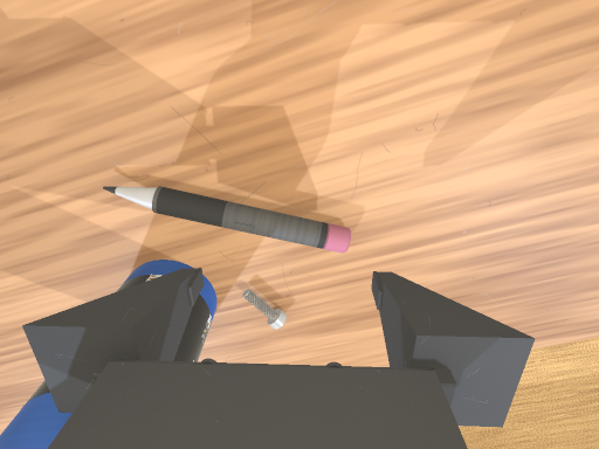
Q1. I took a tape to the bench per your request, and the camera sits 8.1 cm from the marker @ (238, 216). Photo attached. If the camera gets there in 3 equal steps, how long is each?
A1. 2.7 cm

